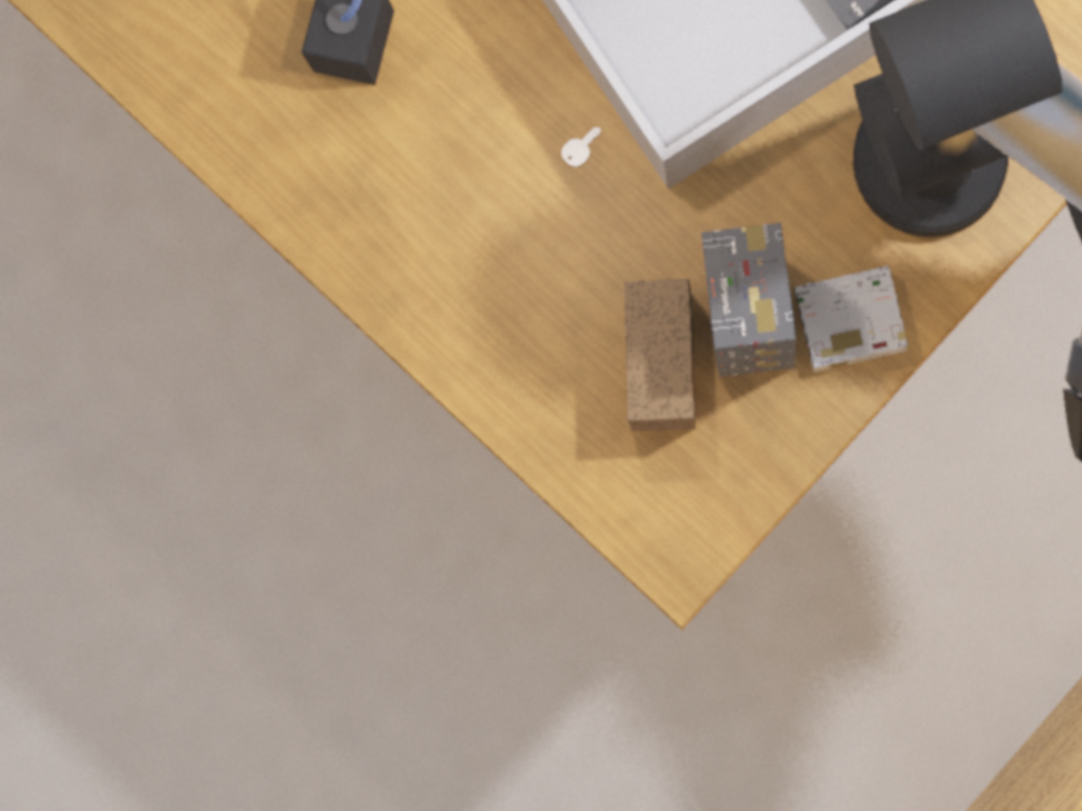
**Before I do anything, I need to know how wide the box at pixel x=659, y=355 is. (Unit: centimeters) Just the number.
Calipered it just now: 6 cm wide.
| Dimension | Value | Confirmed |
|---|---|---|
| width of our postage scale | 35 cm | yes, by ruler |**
6

